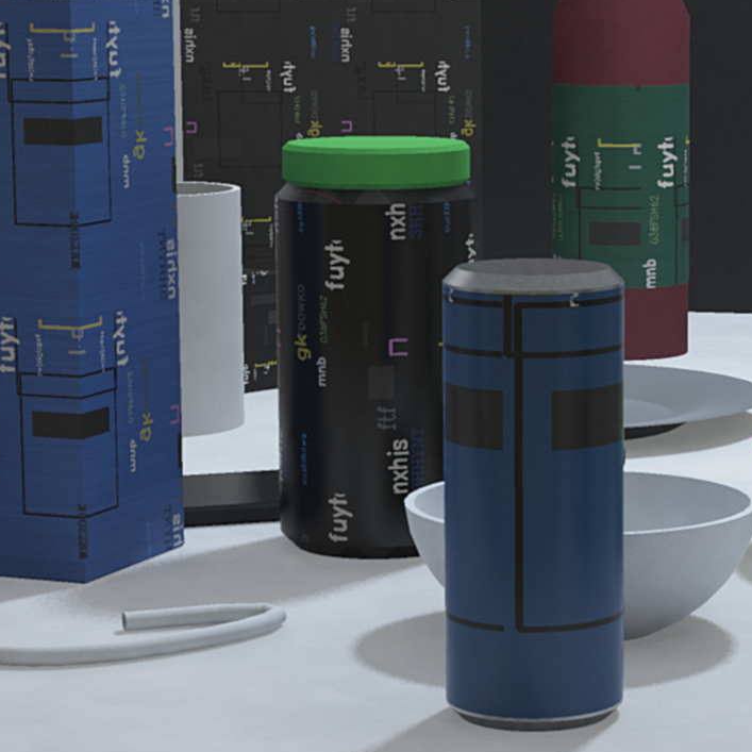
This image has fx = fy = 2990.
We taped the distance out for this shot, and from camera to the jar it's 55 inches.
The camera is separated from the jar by 55 inches.
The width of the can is 2.6 inches.
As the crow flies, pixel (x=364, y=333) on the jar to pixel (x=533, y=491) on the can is 12.7 inches.
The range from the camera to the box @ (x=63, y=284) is 53 inches.
